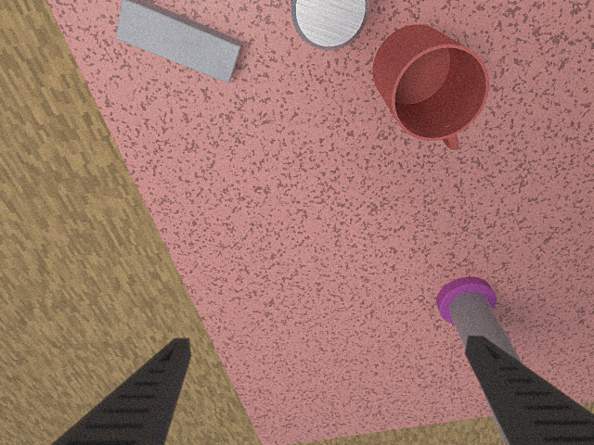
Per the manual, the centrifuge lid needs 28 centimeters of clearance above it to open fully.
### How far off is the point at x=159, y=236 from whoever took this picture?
The point at x=159, y=236 is at a depth of 168.2 centimeters.

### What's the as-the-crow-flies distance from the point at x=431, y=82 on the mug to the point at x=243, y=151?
Between the point at x=431, y=82 on the mug and the point at x=243, y=151, the distance is 24.4 centimeters.

